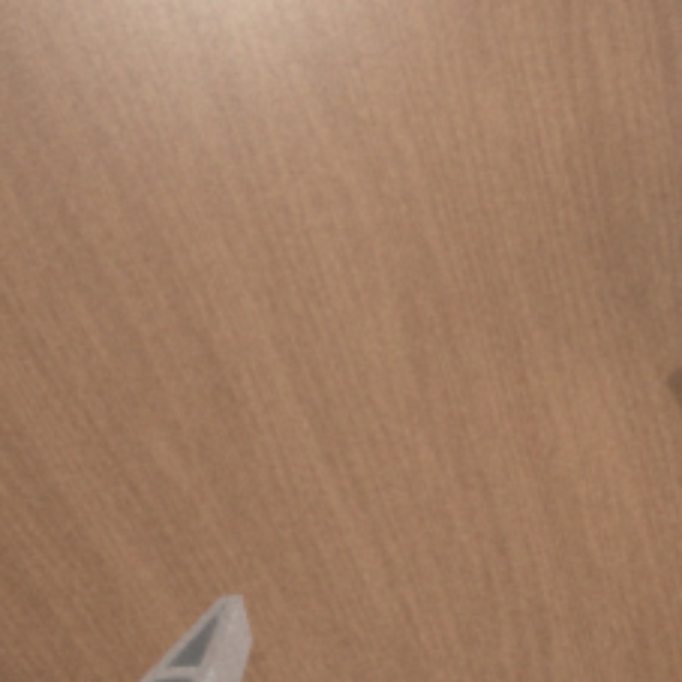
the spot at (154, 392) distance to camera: 35.1 cm
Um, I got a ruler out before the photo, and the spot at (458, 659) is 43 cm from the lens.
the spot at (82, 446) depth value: 38.8 cm
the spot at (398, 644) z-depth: 42.9 cm
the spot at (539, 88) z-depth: 29.1 cm
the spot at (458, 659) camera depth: 43 cm
